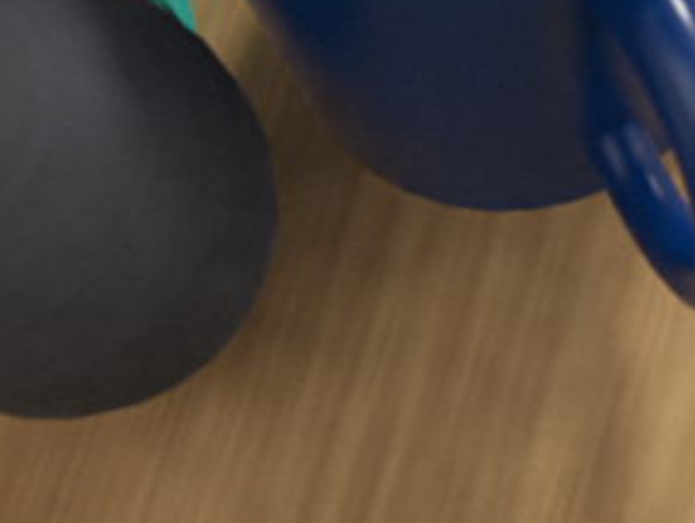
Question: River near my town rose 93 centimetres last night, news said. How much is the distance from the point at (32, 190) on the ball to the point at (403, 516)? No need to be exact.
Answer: 8 centimetres

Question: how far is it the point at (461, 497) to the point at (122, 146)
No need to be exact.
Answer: 8 centimetres

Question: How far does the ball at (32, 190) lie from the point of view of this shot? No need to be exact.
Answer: 12 centimetres

